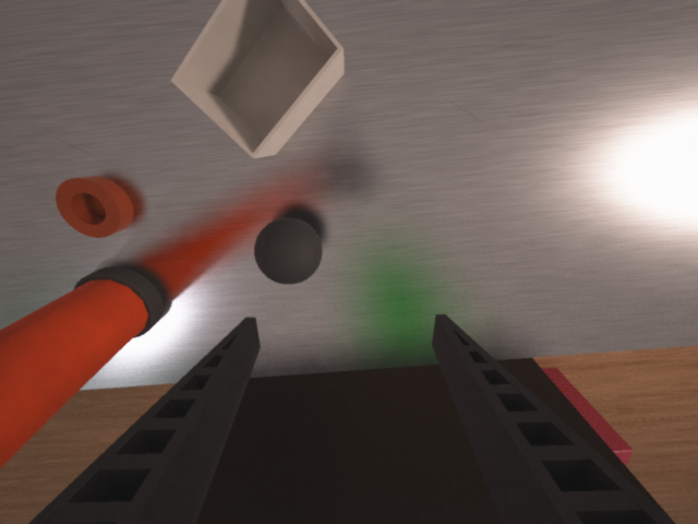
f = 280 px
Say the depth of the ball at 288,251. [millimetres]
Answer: 245
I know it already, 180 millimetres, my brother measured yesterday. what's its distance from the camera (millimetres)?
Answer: 180
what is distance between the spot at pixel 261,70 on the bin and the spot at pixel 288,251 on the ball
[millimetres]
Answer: 118
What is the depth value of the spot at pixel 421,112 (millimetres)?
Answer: 191
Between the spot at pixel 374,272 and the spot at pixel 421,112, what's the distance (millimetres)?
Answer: 125
